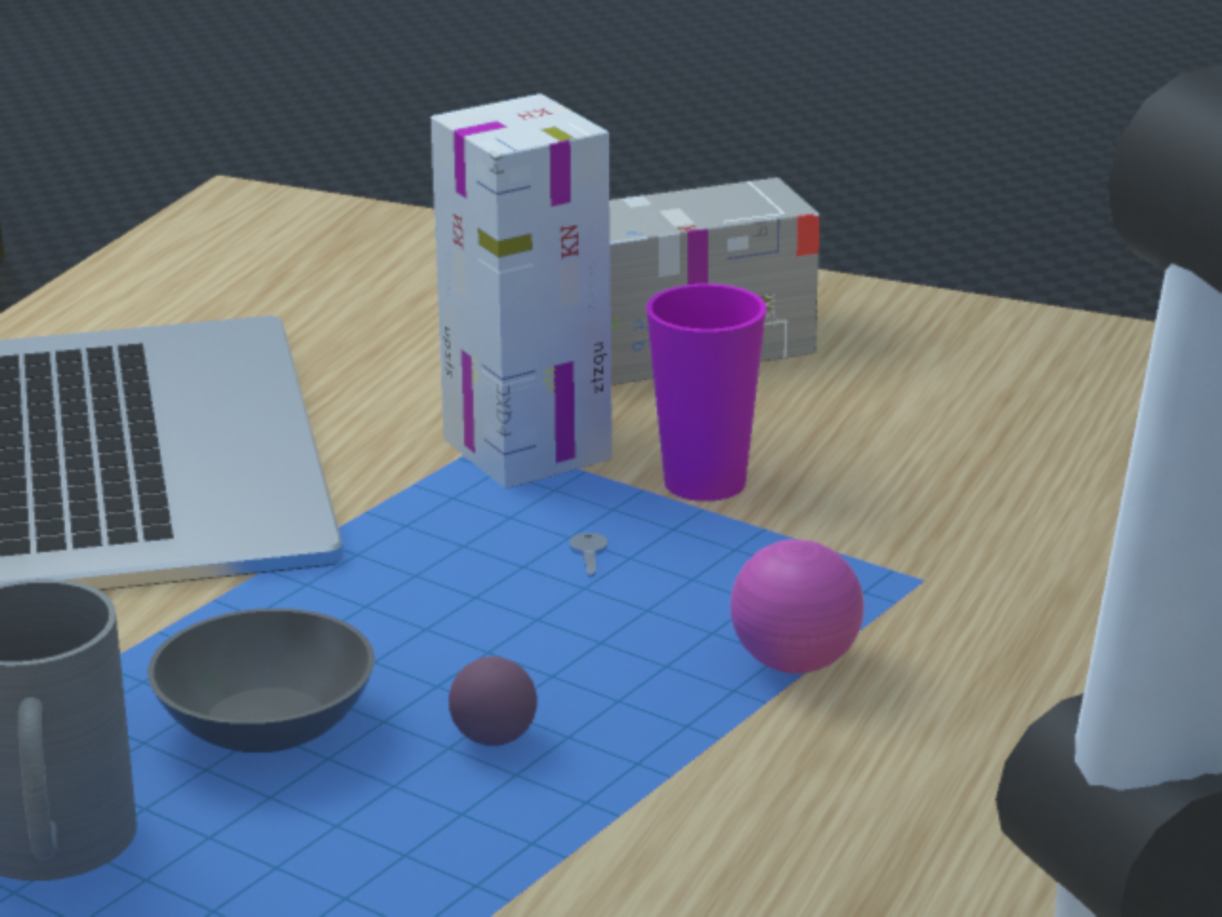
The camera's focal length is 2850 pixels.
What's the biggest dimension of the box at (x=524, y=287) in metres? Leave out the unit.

0.21

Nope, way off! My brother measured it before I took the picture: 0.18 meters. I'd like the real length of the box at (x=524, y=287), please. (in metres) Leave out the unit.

0.18

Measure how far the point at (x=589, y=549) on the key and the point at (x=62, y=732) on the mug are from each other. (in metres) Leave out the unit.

0.32

